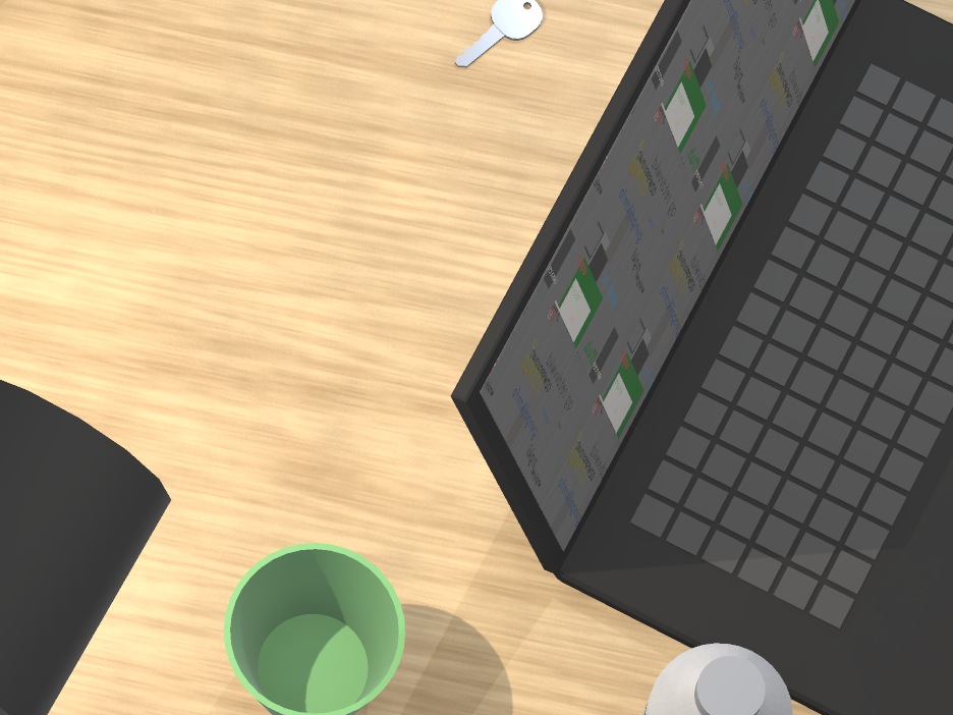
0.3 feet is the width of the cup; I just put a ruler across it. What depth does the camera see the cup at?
7.9 feet

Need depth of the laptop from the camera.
8 feet

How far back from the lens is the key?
8.2 feet

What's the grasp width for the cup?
0.3 feet

